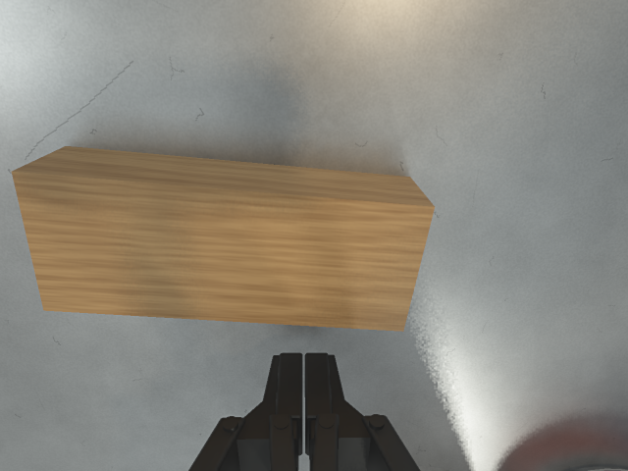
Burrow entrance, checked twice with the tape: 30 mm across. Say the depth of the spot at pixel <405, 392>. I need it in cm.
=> I'd estimate 18.2 cm.
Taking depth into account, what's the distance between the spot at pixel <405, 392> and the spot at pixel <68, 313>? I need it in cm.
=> It's about 14.5 cm.
